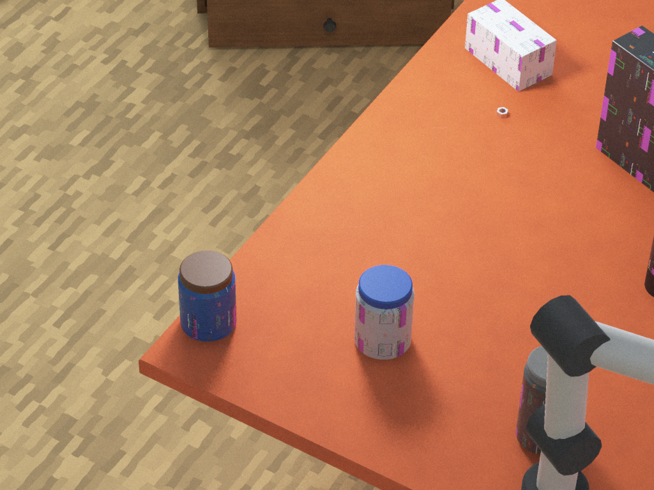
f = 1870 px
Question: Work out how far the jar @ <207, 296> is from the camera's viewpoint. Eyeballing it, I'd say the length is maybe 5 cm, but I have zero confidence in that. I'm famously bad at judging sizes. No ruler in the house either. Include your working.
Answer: Physical size ≈ 12.7 cm
Opposite edges: (205, 250), (208, 340)
Apparent size = sqrt((208 - 205)^2 + (340 - 250)^2) = 90 px
Depth = focal length * physical size / apparent size = 1870 * 12.7 / 90 = 263.9 cm
